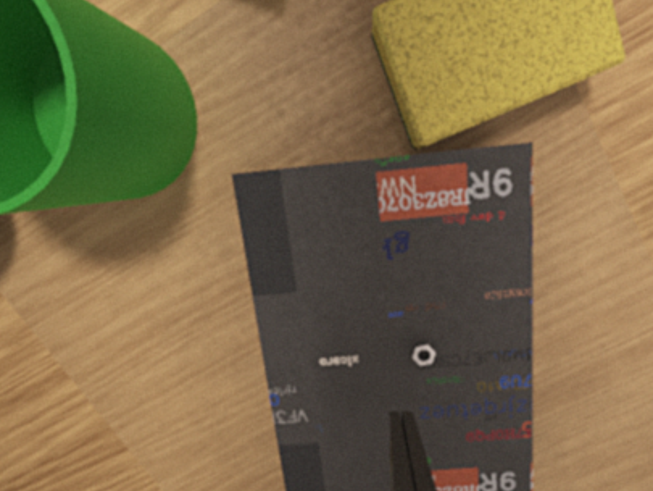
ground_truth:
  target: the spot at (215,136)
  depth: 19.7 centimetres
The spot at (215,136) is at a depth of 19.7 centimetres.
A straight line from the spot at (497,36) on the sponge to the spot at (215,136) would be 14.1 centimetres long.
